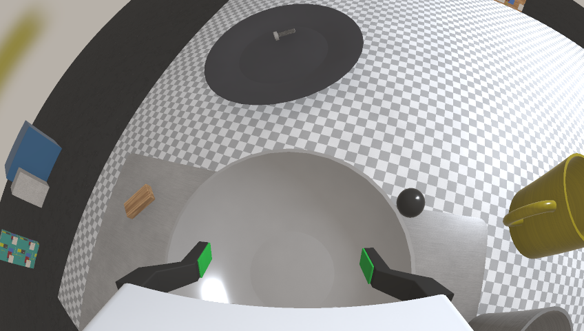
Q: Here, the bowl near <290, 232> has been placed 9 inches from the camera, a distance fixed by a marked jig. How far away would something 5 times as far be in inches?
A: 45 inches
